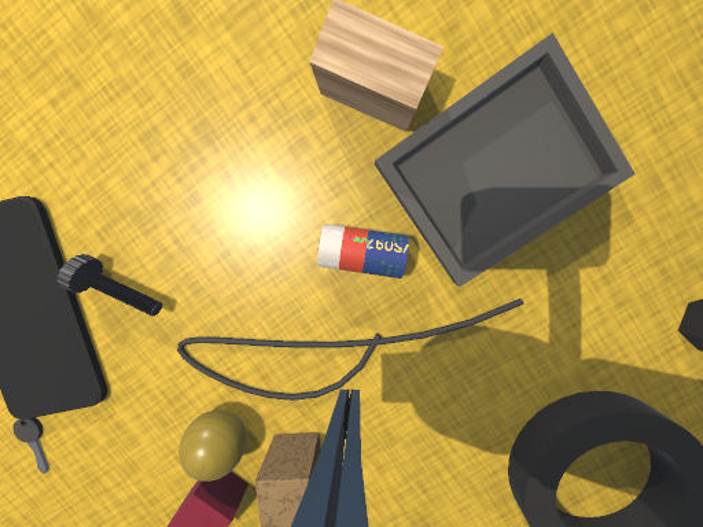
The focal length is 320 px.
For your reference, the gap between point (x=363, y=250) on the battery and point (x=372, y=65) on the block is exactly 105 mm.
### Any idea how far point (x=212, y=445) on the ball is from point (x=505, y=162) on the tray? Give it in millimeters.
Roughly 279 mm

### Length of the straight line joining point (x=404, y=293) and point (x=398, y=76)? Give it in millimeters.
Roughly 141 mm

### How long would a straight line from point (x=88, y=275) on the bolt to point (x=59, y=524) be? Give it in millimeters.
Roughly 236 mm

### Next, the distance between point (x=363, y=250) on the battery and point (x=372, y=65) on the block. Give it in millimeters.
105 mm

